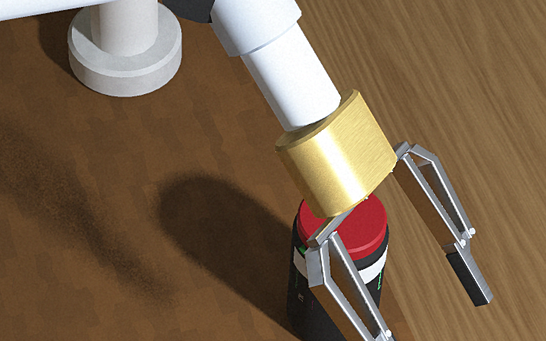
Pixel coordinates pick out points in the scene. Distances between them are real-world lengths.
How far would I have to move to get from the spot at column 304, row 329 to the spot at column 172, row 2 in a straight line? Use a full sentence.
The direct distance between the spot at column 304, row 329 and the spot at column 172, row 2 works out to 47 cm.

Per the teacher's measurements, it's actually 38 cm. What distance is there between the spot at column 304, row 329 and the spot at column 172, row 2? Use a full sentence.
Between the spot at column 304, row 329 and the spot at column 172, row 2, the distance is 38 cm.

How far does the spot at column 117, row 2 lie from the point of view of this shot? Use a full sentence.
Along the camera's viewing axis, the spot at column 117, row 2 is 137 cm out.

